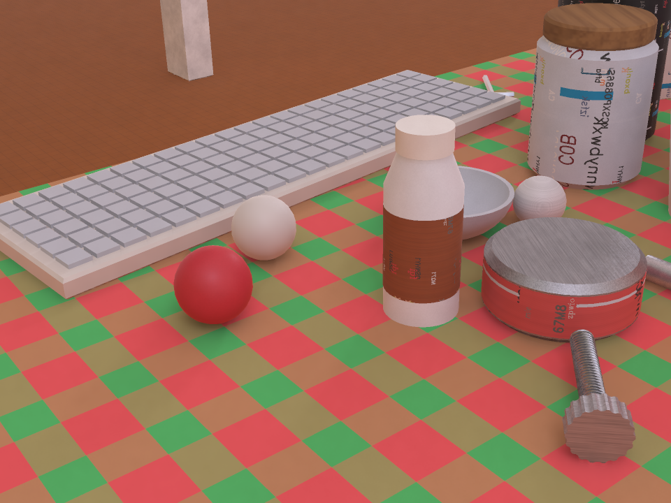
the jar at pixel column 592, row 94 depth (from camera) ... 60.2cm
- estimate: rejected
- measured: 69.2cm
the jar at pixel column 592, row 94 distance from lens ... 69.2cm
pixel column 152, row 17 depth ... 432cm
